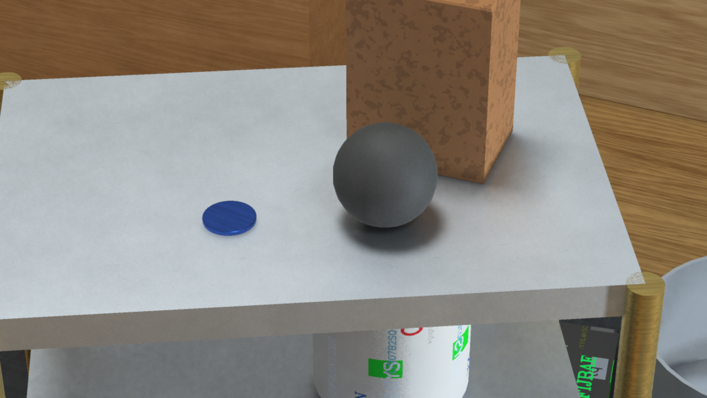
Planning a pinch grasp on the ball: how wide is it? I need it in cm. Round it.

4

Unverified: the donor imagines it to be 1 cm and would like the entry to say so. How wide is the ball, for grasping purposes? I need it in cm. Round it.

4

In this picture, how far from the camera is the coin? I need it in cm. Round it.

75

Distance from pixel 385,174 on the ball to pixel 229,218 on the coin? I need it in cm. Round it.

7

